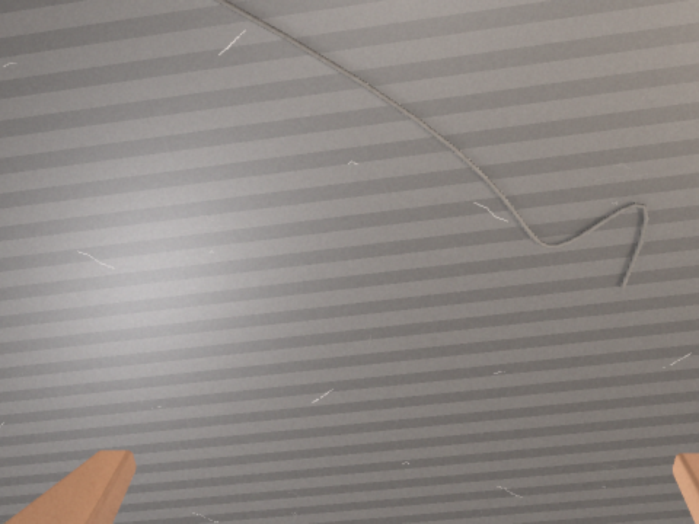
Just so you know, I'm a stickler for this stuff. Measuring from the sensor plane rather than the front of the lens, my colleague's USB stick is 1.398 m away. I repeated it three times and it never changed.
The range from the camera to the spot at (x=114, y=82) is 0.372 m.
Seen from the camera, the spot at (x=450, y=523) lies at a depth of 0.549 m.
